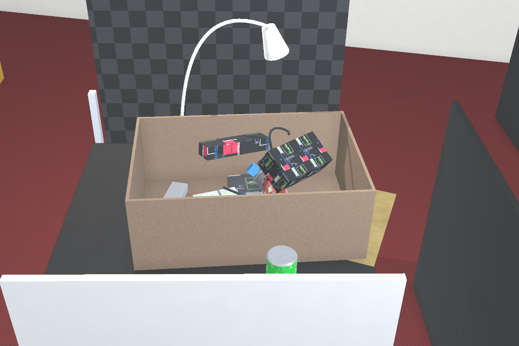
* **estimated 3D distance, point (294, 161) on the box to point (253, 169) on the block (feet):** 0.8
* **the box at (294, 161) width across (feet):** 0.4
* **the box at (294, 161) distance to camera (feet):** 5.3
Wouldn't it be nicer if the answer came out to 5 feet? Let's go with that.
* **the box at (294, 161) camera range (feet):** 5.3
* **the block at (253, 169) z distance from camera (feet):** 5.9
